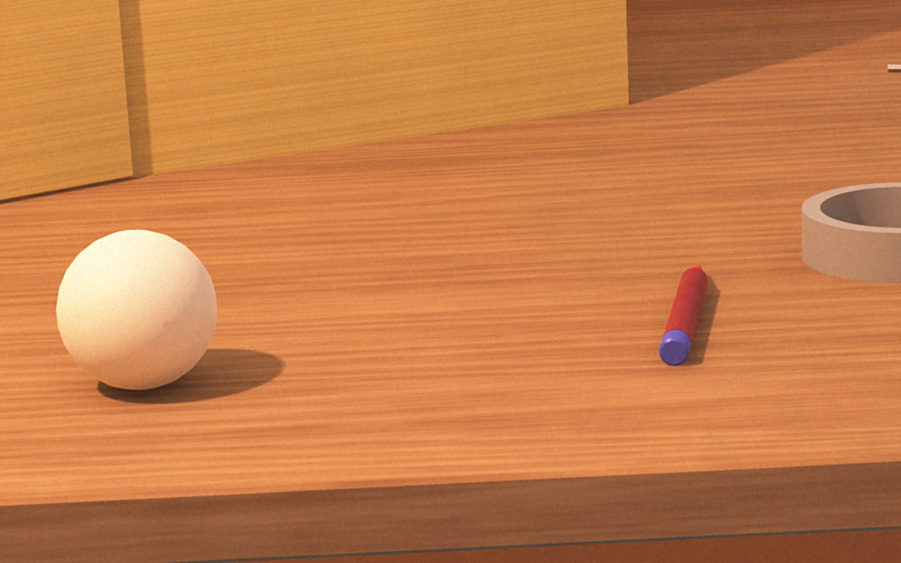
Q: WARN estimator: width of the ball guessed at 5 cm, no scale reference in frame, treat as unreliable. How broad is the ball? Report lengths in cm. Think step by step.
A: Depth ~ 104.5 cm
Opposite edges: (56, 310), (216, 310)
Apparent size = 216 - 56 = 160 px
Focal length ~ 2530 px
Actual size = depth * apparent size / focal length = 104.5 * 160 / 2530 = 6.6 cm
